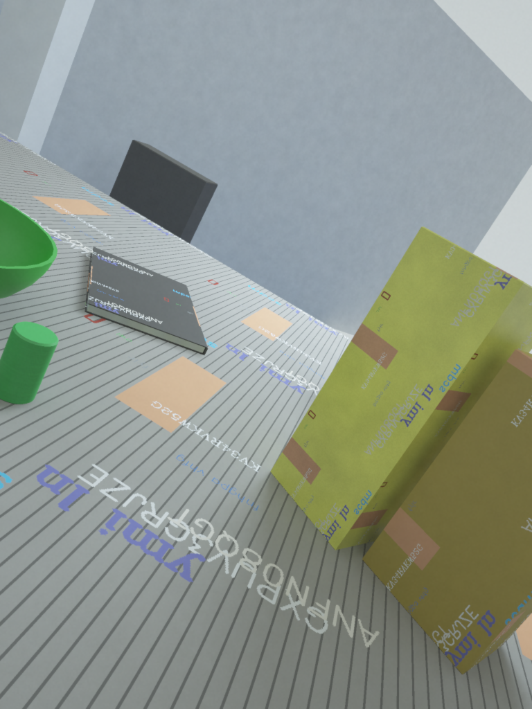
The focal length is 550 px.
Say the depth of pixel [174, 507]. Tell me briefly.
I'd estimate 0.322 m.

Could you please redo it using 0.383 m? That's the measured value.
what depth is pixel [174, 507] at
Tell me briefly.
0.383 m.

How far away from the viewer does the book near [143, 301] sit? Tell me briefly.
Depth: 0.674 m.

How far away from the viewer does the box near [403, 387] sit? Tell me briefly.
The depth is 0.409 m.

